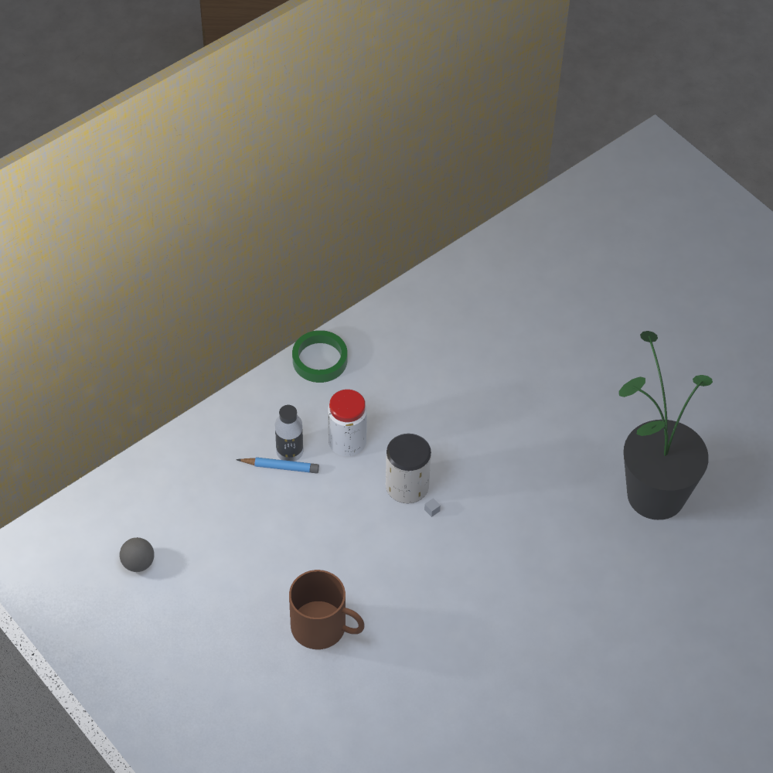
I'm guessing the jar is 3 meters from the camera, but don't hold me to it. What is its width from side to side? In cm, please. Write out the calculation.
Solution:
Distance ≈ 324.2 cm
Opposite edges: (328, 422), (366, 422)
Apparent span = 366 − 328 = 38 px
Focal length ≈ 1930 px
Physical span = distance × apparent span ÷ focal length = 324.2 × 38 ÷ 1930 = 6.4 cm
